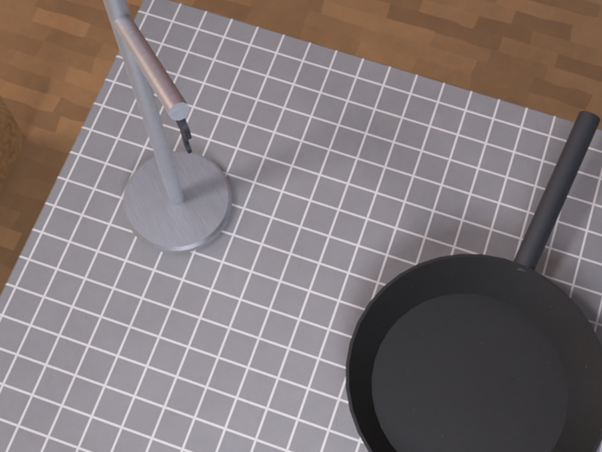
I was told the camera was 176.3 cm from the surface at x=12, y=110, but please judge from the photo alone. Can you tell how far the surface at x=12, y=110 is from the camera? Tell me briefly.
Along the camera's viewing axis, the surface at x=12, y=110 is 167.2 cm out.
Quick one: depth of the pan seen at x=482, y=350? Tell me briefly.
The camera sees the pan seen at x=482, y=350 at a depth of 89.3 cm.
